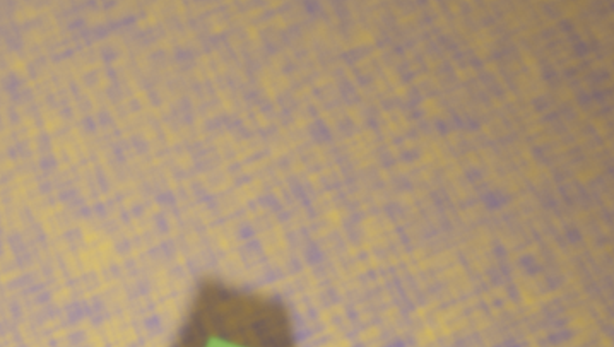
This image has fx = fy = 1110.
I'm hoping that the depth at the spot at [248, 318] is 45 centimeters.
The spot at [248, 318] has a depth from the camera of 46 centimeters.
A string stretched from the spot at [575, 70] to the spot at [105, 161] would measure 21 centimeters.
